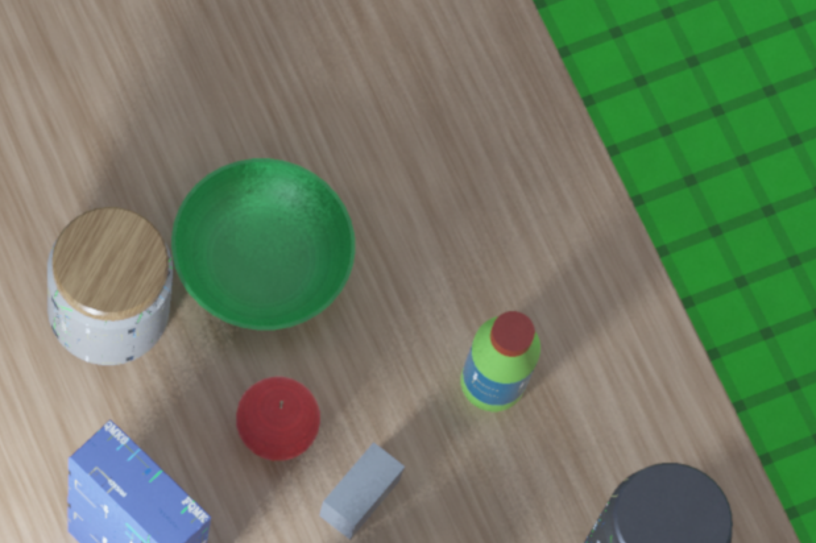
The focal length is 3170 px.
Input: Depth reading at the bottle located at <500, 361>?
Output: 2.24 metres
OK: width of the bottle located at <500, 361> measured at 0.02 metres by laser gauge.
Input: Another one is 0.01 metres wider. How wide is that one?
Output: 0.03 metres
